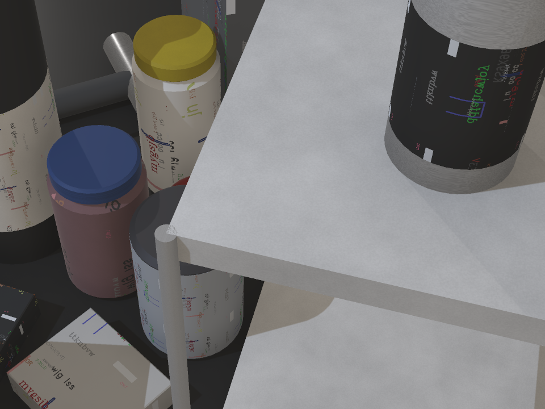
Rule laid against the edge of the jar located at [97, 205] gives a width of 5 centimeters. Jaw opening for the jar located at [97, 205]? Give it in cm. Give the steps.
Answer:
True size = 5.0 cm, as given
No estimate is needed, so the answer is 5.0 cm.
